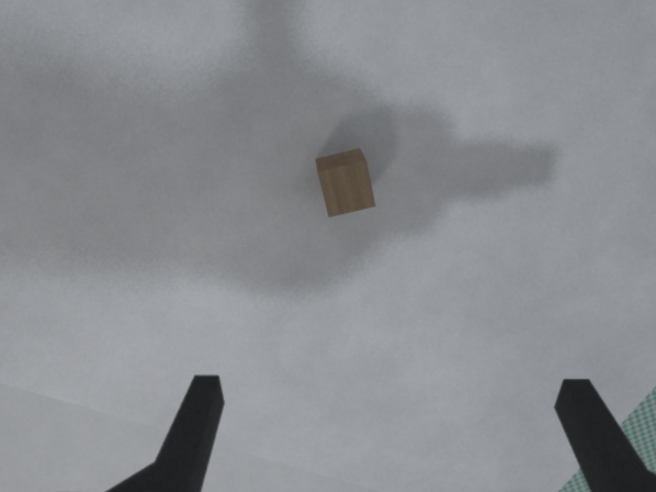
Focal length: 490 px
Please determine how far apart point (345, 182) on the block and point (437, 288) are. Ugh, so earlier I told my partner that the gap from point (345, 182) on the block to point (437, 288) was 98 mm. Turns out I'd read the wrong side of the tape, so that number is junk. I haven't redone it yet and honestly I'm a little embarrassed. About 88 mm apart.
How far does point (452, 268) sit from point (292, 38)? It's about 137 mm.
